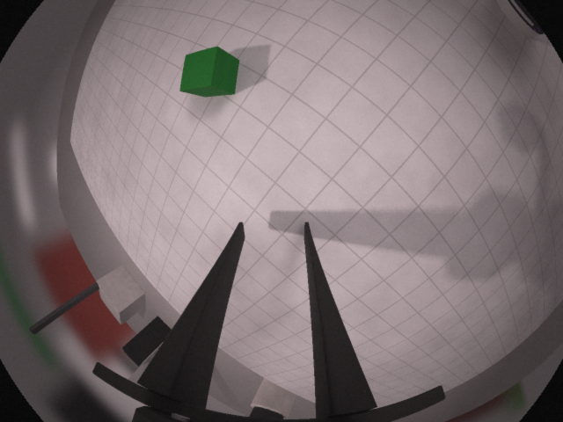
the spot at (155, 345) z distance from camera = 141.6 cm.
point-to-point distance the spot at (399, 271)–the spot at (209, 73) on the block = 18.7 cm.
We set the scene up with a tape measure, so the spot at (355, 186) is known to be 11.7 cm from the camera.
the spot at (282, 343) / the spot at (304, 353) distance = 2.9 cm.
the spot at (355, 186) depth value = 11.7 cm.
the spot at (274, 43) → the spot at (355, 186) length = 11.3 cm.
